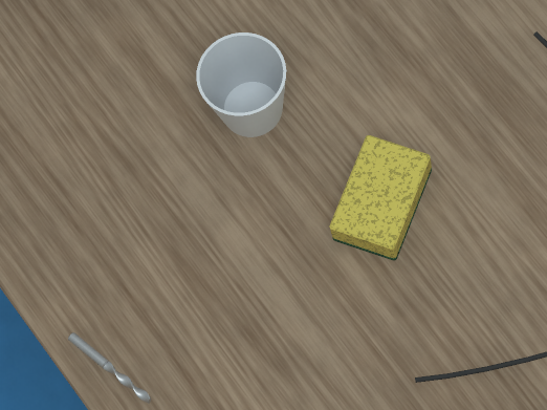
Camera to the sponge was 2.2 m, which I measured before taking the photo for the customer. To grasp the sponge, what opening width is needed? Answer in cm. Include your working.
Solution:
Depth ≈ 220.0 cm (from the question)
Edges: (347, 184), (415, 211)
Apparent size = √((415 − 347)² + (211 − 184)²) = 73 px
Focal length ≈ 2360 px
True size = depth × apparent size / focal length = 220.0 × 73 / 2360 = 6.8 cm
